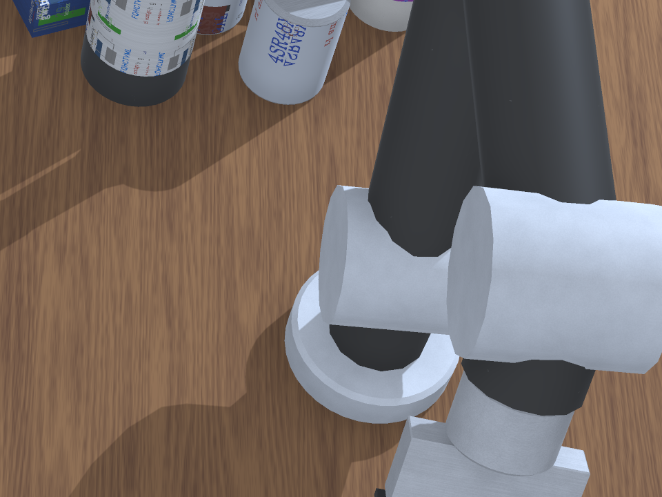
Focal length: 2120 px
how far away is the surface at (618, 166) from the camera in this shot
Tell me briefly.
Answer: The surface at (618, 166) is at a depth of 1.8 m.
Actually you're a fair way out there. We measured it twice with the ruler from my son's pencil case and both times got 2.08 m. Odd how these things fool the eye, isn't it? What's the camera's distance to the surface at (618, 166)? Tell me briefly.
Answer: The surface at (618, 166) is at a depth of 2.08 m.
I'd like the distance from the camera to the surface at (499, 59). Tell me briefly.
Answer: Along the camera's viewing axis, the surface at (499, 59) is 1.47 m out.
